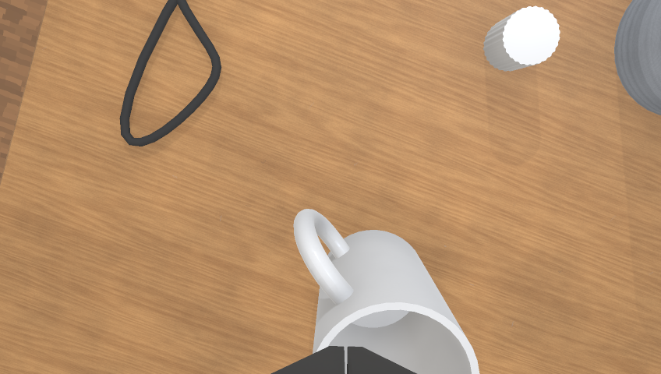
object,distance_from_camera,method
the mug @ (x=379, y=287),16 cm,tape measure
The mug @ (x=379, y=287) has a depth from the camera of 16 cm.
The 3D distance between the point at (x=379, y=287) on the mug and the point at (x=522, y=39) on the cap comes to 12.9 cm.
